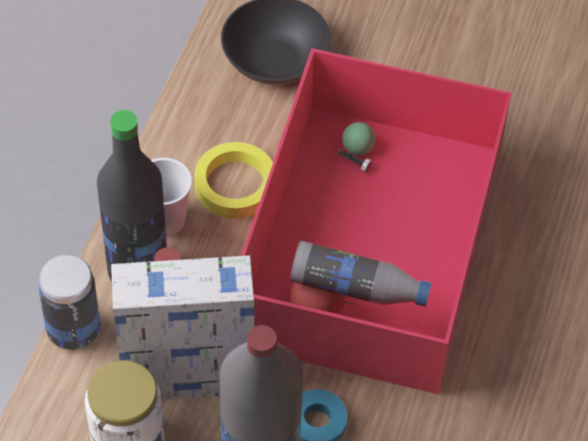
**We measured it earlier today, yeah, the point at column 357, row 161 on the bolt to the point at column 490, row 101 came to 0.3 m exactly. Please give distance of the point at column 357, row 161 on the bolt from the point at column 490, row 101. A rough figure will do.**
0.3 m.

